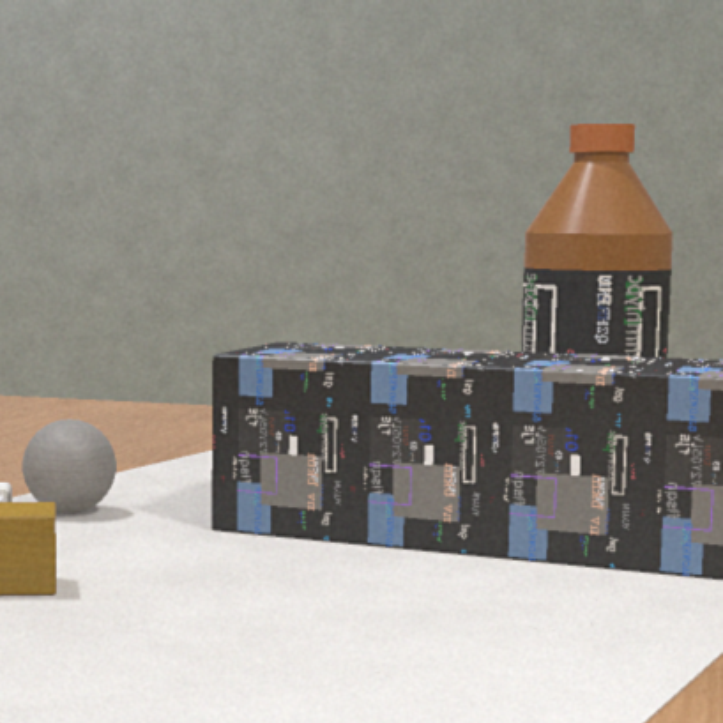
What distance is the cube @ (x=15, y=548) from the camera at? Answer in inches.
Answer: 21
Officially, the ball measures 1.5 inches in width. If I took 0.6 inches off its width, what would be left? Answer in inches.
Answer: 0.9
